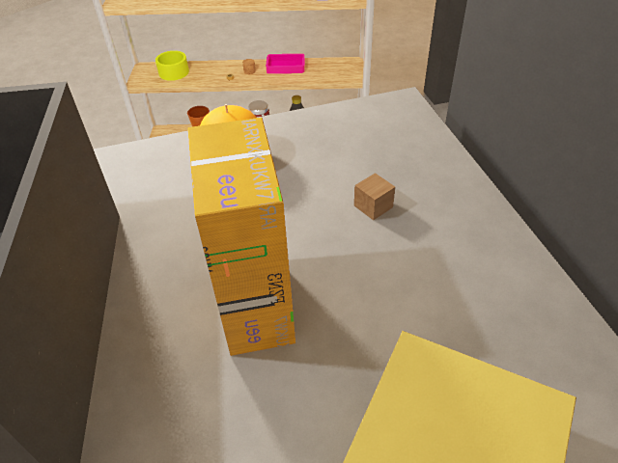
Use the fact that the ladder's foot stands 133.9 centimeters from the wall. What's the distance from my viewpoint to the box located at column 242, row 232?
About 37.8 centimeters
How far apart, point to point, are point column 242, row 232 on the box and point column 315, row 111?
About 40.3 centimeters
